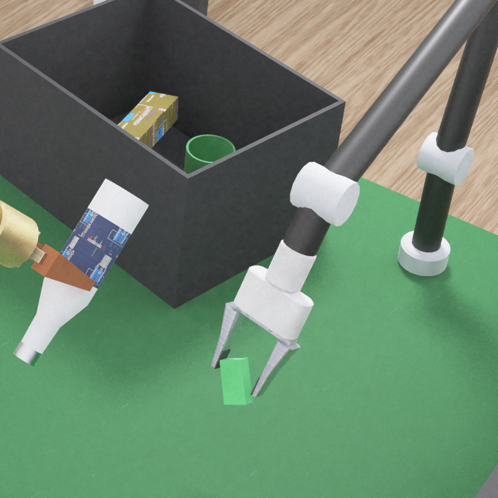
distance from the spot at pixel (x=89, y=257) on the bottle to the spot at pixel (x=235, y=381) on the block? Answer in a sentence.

A string stretched from the spot at pixel (x=89, y=257) on the bottle to the spot at pixel (x=235, y=381) on the block would measure 23 cm.

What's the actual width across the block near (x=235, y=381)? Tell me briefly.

In reality, the block near (x=235, y=381) is 3 cm wide.

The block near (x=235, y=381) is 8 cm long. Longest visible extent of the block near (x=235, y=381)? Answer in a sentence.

The overall length of the block near (x=235, y=381) works out to 8 cm.

